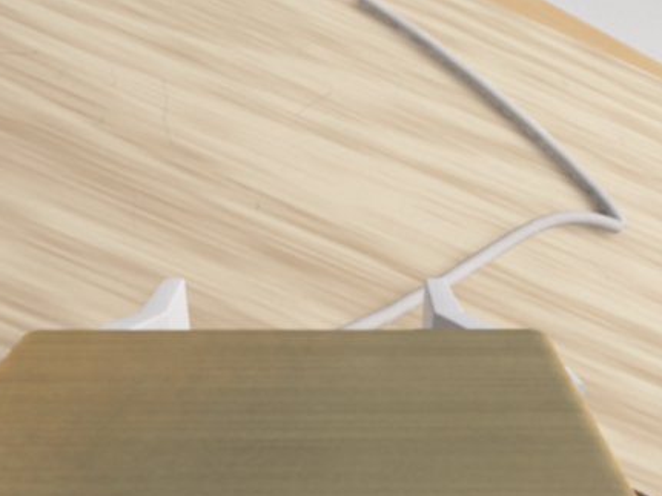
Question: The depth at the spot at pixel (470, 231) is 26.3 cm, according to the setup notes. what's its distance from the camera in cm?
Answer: 26.3 cm.

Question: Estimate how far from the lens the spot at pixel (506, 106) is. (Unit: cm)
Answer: 28.7 cm.

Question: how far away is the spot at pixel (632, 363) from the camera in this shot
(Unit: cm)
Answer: 25.3 cm.

